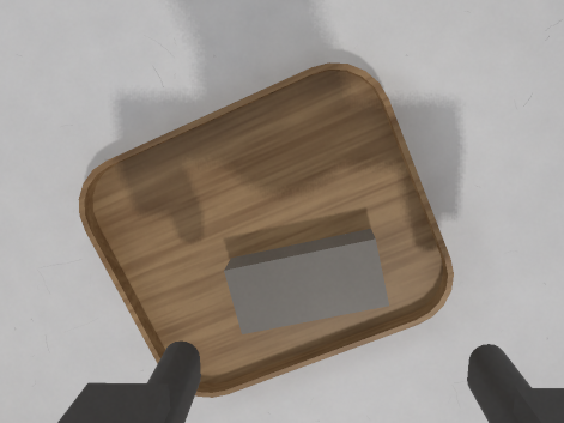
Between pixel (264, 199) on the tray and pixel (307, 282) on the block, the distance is 42 millimetres.
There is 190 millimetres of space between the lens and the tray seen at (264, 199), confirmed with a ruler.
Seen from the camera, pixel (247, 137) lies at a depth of 184 millimetres.
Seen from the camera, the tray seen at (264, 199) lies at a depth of 190 millimetres.
